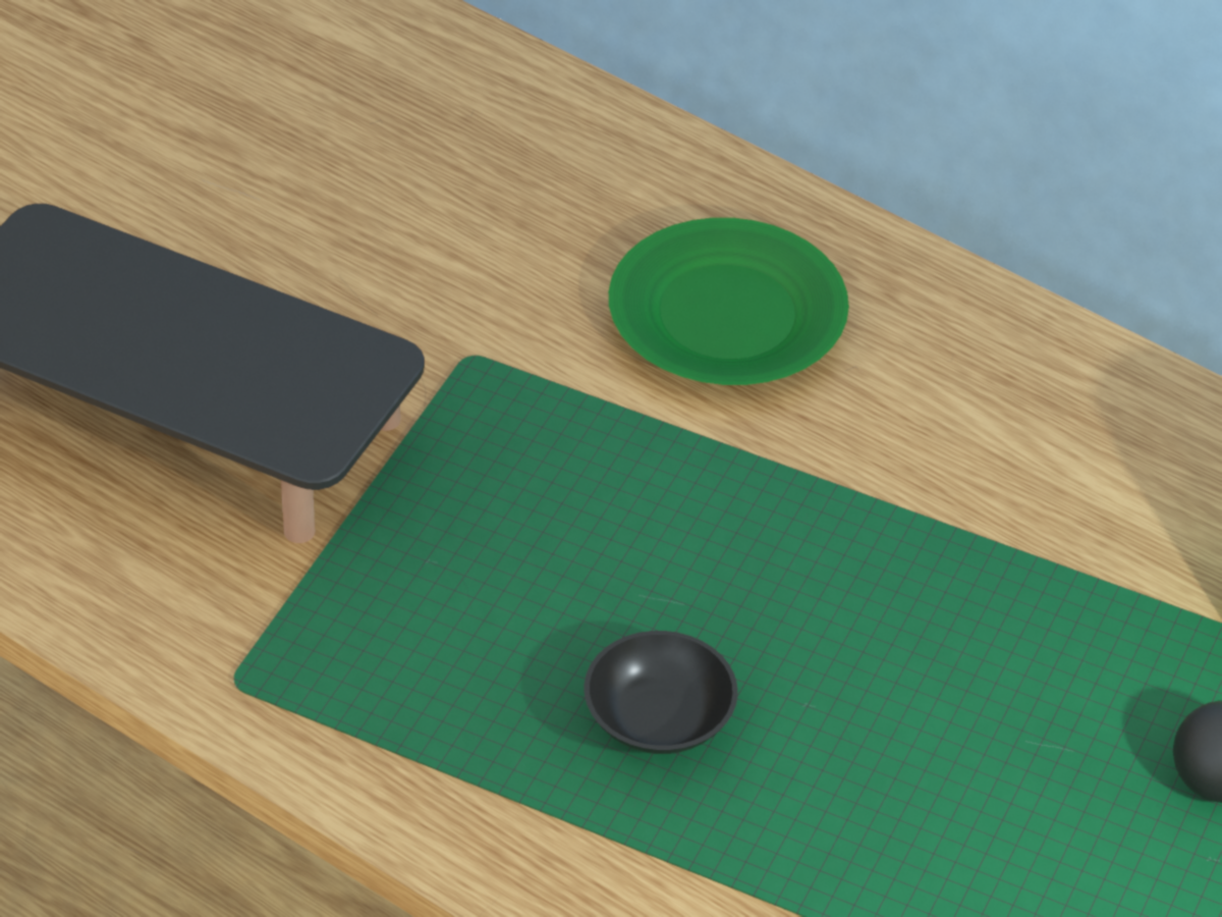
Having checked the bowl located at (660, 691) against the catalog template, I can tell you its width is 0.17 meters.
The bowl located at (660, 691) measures 0.17 meters across.
